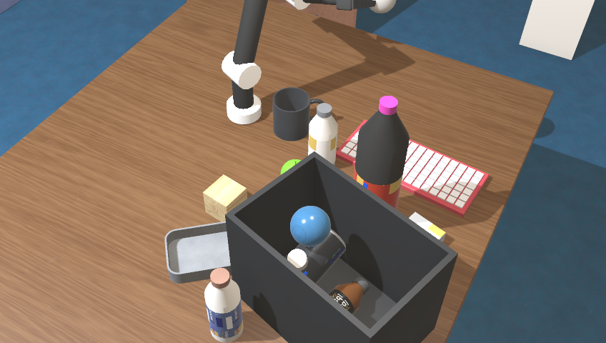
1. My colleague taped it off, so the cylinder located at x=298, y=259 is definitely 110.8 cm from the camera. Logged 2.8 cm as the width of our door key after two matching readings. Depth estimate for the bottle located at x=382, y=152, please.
115.1 cm
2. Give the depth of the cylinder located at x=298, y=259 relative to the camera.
110.8 cm
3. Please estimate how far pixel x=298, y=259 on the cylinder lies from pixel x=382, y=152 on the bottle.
23.6 cm
